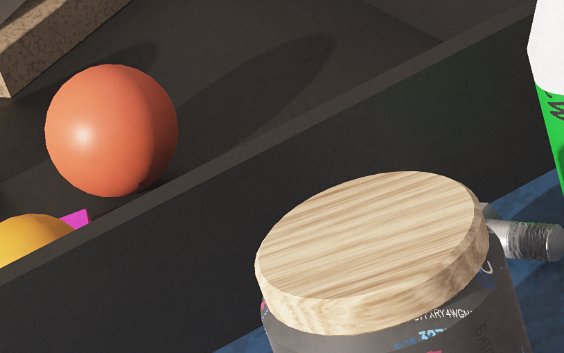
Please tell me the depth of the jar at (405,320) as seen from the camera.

Approximately 54.7 centimeters.

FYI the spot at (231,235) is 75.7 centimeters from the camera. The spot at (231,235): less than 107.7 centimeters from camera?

Yes.

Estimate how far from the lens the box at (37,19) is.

Approximately 110.4 centimeters.

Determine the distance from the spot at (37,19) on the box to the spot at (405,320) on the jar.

Approximately 57.6 centimeters.

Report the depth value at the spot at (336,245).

Approximately 61.4 centimeters.

